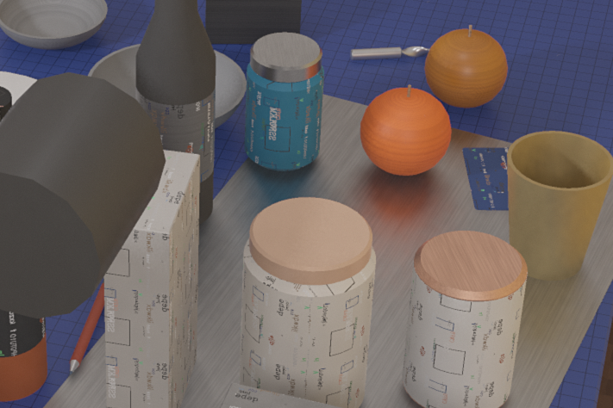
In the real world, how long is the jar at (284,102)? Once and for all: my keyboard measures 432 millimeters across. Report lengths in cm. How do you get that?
Distance from the camera ≈ 149.8 cm
Edges: (281, 170), (286, 33)
Size in pixels = √((286 − 281)² + (170 − 33)²) = 137 px
Focal length ≈ 1880 px
Actual size = distance from the camera × size in pixels ÷ focal length = 149.8 × 137 ÷ 1880 = 10.9 cm
